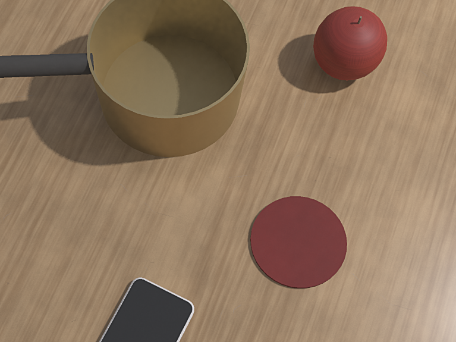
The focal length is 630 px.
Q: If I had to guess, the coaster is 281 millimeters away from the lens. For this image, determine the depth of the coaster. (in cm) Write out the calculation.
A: Real size ≈ 10.4 cm
Edge pixels: (250, 242), (346, 242)
Size in the image = 346 − 250 = 96 px
Depth = focal length × real size ÷ size in the image = 630 × 10.4 ÷ 96 = 68.2 cm
